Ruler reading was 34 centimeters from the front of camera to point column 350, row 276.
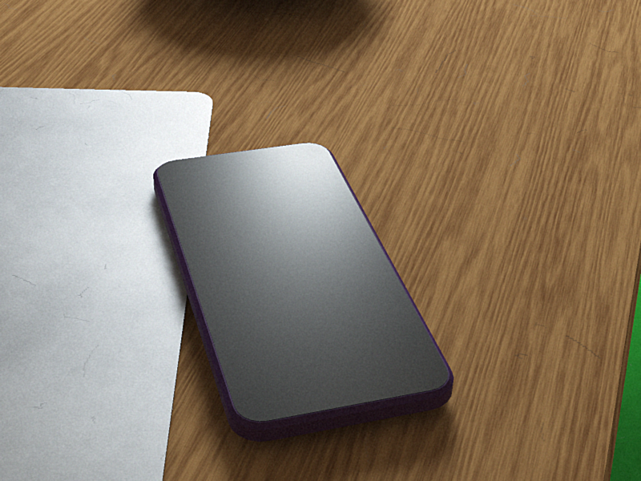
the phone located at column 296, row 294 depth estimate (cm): 33.3
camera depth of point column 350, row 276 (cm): 34
